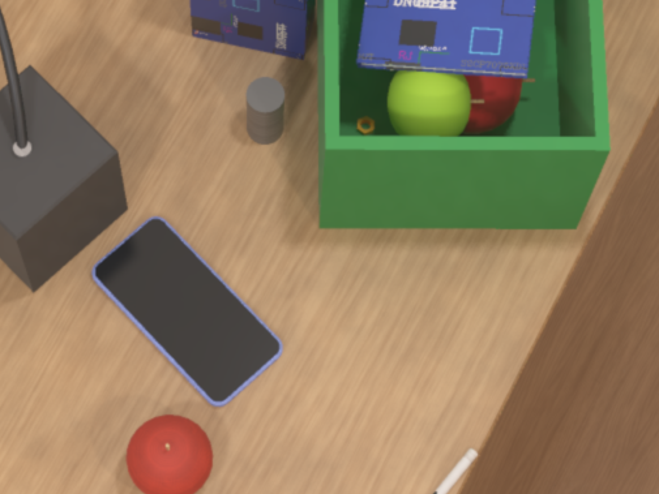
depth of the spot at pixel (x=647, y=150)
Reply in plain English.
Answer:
Its depth is about 2.7 m.
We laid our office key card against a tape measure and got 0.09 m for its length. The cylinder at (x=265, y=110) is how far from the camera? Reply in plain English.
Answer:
Around 1.62 m.
